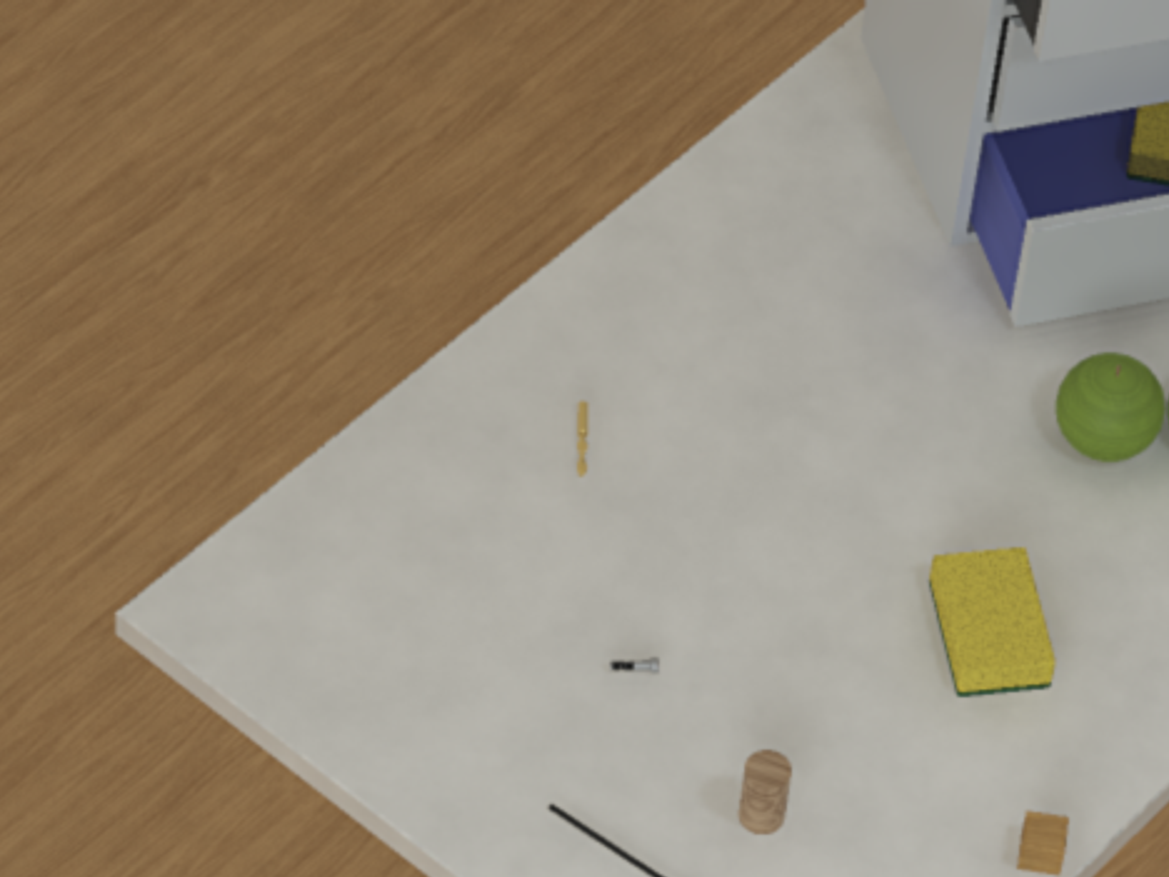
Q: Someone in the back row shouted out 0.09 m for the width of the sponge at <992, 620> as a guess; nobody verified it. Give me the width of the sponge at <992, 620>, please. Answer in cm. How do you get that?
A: Distance ≈ 364.5 cm
Opposite edges: (941, 634), (1041, 609)
Span in pixels = sqrt((1041 - 941)^2 + (634 - 609)^2) = 103 px
Focal length ≈ 4970 px
True span = distance * span in pixels / focal length = 364.5 * 103 / 4970 = 7.6 cm
